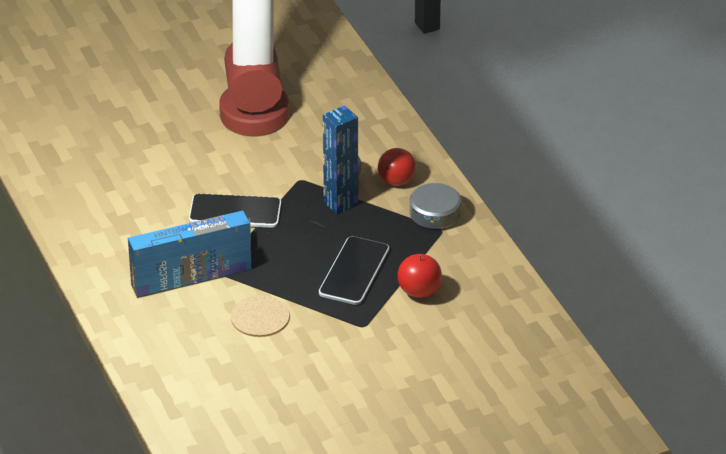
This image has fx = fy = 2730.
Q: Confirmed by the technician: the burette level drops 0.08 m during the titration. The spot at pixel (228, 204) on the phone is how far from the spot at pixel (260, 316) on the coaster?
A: It comes to 0.27 m.
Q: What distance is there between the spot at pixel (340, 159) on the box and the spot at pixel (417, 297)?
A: It's about 0.27 m.
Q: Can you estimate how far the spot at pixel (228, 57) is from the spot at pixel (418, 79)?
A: They're about 1.24 m apart.
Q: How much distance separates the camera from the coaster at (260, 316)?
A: 4.34 m, roughly.
